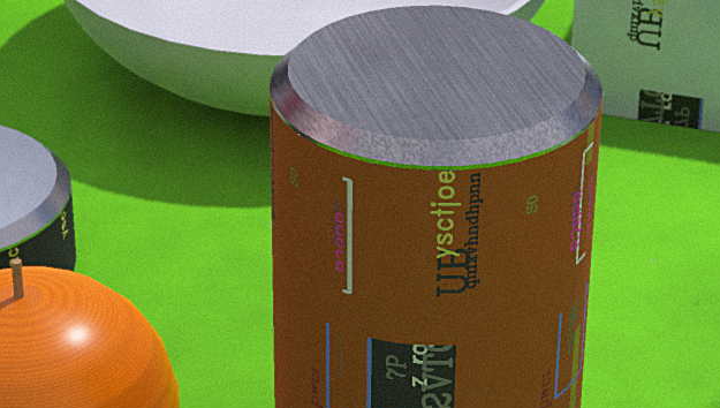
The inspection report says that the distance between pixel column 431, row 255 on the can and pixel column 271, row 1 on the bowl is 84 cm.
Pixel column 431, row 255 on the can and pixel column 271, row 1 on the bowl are 84 cm apart.
